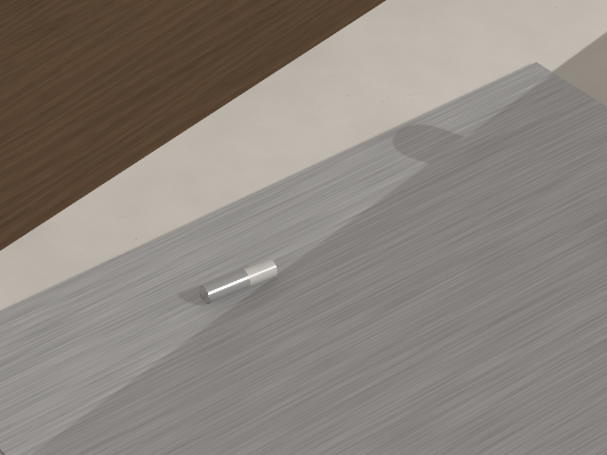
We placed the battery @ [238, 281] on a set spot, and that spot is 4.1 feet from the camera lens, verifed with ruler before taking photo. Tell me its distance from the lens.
4.1 feet

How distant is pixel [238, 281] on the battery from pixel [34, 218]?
4.3 feet

